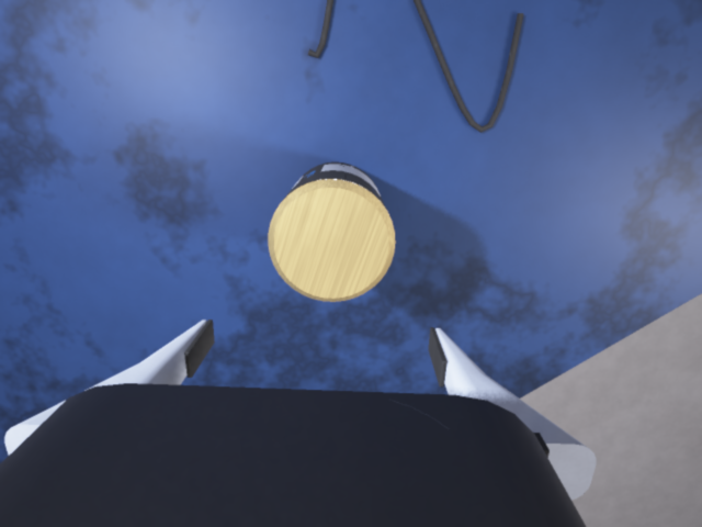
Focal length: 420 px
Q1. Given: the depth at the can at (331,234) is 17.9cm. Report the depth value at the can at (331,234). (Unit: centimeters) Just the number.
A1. 17.9

